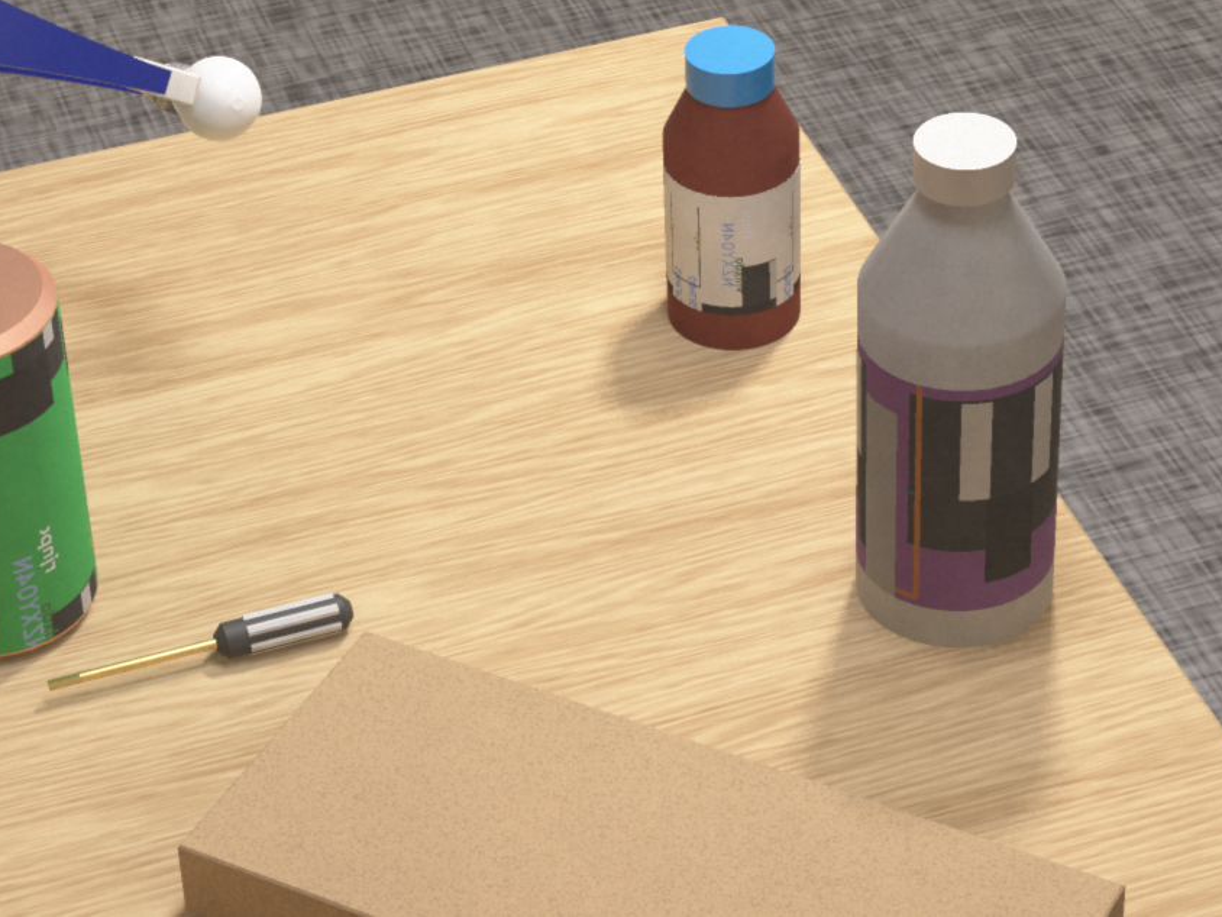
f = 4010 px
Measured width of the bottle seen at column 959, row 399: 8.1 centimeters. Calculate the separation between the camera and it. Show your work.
True size ≈ 8.1 cm (as stated)
Edges: (858, 379), (1062, 381)
Size in the image = sqrt((1062 - 858)^2 + (381 - 379)^2) = 204 px
Distance = focal length * true size / size in the image = 4010 * 8.1 / 204 = 159.2 cm
